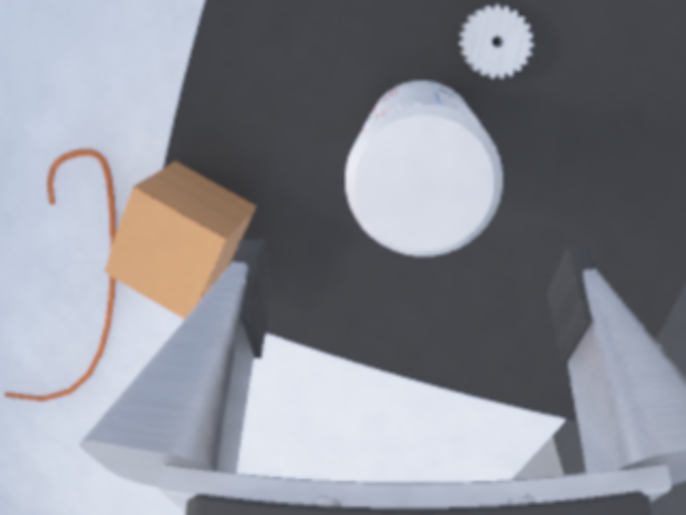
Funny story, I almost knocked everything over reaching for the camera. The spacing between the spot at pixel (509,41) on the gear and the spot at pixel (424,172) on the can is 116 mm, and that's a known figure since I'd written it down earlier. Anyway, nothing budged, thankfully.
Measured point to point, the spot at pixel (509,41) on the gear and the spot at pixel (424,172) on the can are 116 mm apart.
